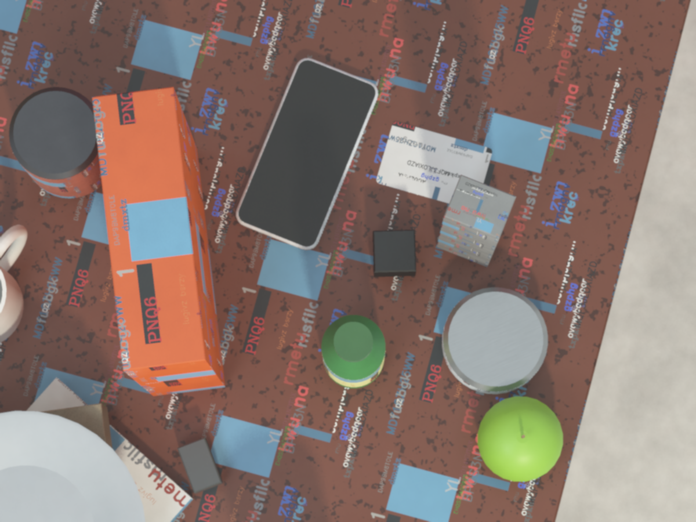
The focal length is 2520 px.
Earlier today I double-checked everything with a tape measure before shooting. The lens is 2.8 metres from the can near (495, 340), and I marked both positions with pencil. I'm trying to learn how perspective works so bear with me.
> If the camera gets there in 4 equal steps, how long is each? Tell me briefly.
Going by the figure you gave, it's 0.7 metres.
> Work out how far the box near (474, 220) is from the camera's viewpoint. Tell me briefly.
2.61 metres.
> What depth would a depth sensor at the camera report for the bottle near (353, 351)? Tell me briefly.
It's 2.64 metres away.
